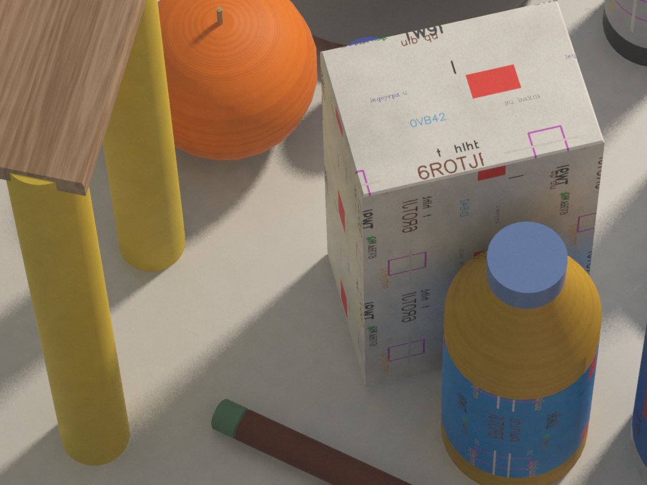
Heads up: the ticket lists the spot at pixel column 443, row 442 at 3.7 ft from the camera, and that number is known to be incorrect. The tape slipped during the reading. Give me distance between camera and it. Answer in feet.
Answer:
~4.4 ft.
